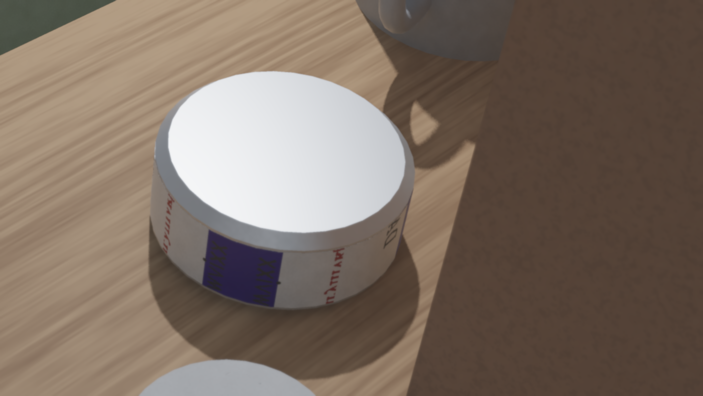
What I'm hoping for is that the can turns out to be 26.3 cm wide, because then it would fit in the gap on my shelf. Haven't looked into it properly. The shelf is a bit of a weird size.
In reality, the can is 8.2 cm wide.
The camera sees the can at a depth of 47.7 cm.
